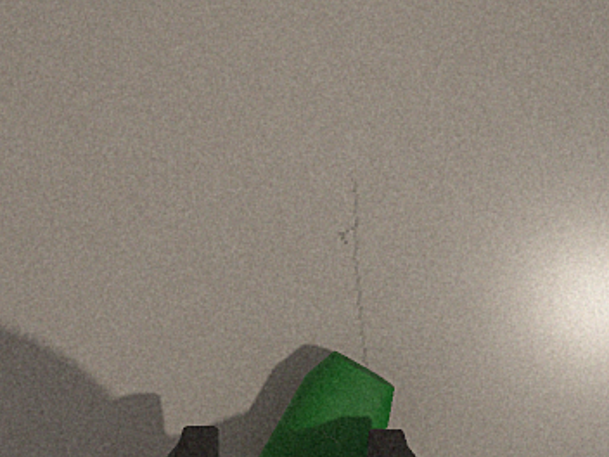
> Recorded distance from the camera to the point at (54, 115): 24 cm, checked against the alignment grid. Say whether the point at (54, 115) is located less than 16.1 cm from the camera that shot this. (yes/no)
no
